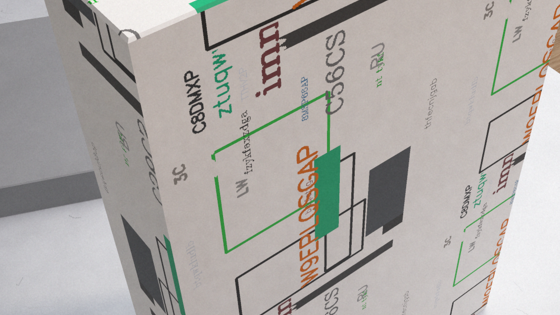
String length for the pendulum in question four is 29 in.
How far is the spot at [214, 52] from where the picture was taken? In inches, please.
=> 7.6
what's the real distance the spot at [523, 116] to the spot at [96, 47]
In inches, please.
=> 7.6
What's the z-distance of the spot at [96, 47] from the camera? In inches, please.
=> 7.8
